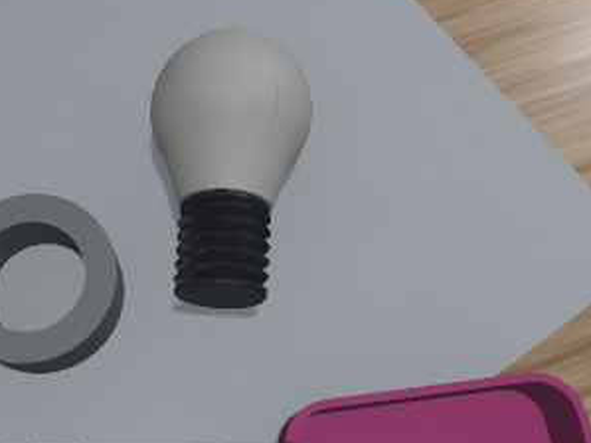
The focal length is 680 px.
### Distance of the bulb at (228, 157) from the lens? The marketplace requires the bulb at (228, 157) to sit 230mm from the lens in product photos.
The bulb at (228, 157) sits about 179mm away.

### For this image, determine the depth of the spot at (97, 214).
It's roughly 209mm from the lens.

